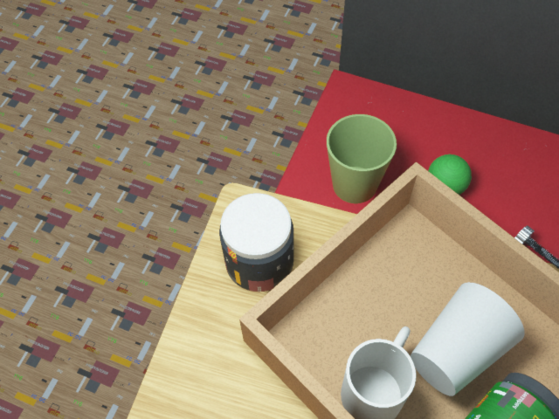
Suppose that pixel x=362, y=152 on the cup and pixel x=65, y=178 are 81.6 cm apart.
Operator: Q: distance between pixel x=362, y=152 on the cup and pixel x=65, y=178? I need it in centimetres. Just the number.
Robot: 81.6
